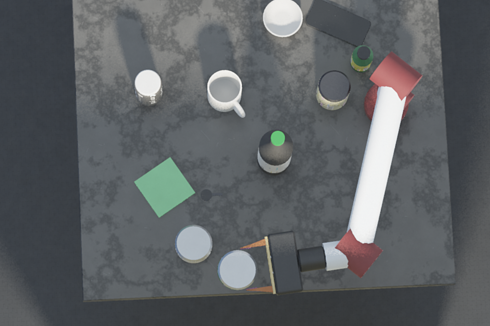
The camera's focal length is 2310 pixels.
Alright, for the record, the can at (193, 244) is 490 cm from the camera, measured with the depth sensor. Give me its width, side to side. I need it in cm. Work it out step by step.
Distance from the camera ≈ 490.0 cm (given)
Edge pixels: (175, 244), (212, 244)
Apparent size = 212 − 175 = 37 px
True size = distance from the camera × apparent size ÷ focal length = 490.0 × 37 ÷ 2310 = 7.8 cm
